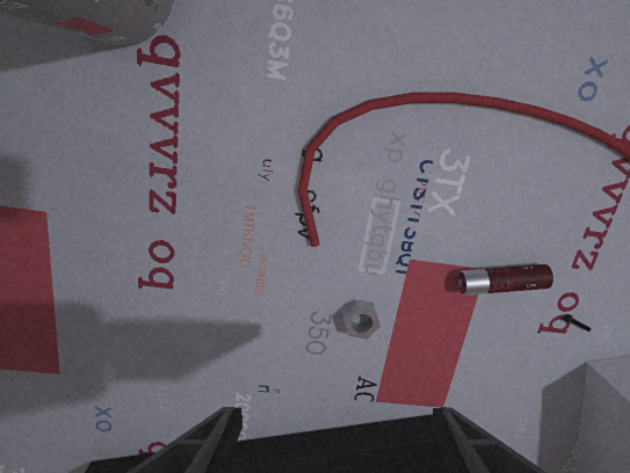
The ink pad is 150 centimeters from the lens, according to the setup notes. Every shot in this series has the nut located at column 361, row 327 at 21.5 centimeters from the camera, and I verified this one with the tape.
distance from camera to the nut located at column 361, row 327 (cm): 21.5
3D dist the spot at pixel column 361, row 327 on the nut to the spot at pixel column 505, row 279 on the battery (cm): 7.7
